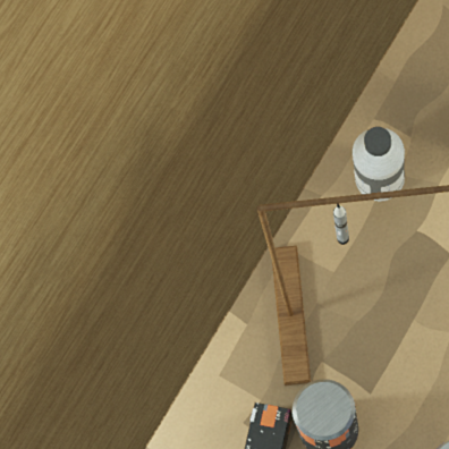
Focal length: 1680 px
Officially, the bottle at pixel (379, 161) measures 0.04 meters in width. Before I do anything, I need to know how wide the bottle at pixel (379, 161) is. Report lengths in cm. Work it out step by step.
Physical size = 4.0 cm, as given
No estimate is needed, so the answer is 4.0 cm.
